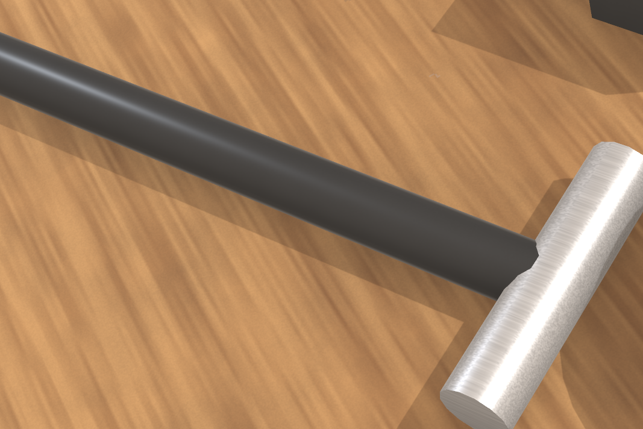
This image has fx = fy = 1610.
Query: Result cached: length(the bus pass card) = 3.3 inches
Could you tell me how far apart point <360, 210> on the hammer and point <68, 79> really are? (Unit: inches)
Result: Approx. 5.8 inches.
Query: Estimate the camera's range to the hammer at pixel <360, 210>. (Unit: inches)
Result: Approx. 22.8 inches.
